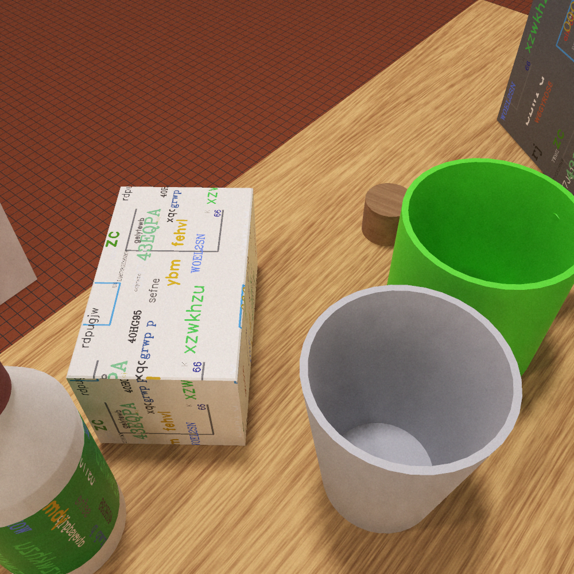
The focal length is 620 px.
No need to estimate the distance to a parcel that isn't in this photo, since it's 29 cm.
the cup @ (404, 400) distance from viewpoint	29.6 cm
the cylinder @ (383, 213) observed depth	37.7 cm
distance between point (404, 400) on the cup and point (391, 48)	198.1 cm
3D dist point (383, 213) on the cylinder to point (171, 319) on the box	15.9 cm
